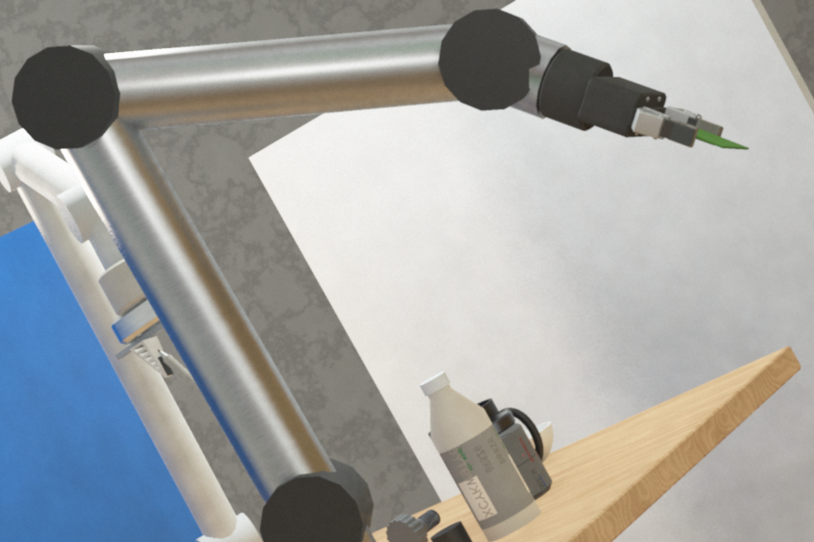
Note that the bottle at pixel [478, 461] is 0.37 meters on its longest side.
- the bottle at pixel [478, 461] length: 0.37 meters
